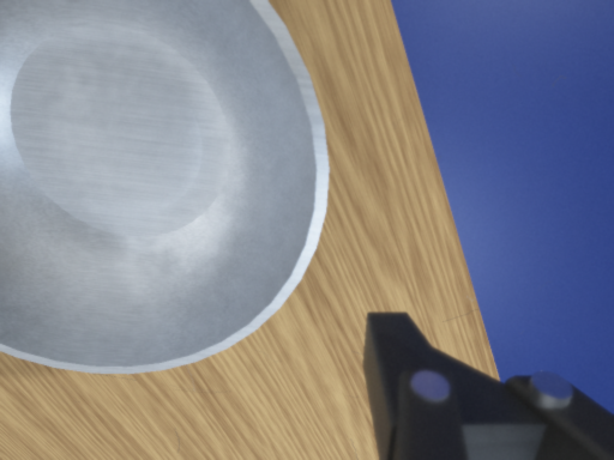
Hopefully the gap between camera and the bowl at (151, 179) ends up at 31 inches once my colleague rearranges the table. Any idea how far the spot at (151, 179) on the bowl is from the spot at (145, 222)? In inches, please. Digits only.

0.7

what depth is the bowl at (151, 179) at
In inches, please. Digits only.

5.7

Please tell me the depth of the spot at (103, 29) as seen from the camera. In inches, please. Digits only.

4.8

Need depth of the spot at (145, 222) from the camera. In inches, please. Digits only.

5.9

